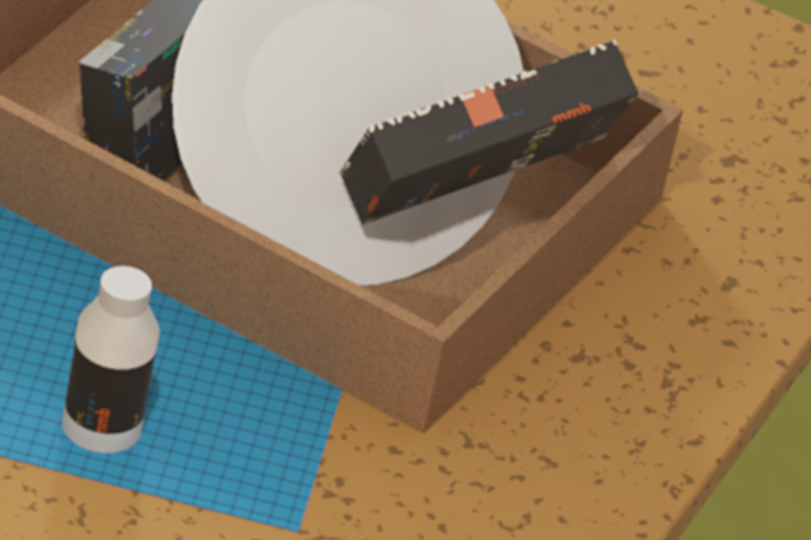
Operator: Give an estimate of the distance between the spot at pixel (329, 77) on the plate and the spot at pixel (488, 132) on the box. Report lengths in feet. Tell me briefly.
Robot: approx 0.5 feet
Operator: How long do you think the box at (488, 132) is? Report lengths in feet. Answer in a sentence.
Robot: My estimate is 0.6 feet.
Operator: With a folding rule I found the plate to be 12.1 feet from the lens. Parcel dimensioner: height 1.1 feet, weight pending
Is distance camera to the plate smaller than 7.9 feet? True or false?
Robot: false
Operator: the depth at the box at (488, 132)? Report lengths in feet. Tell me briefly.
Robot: 11.8 feet.
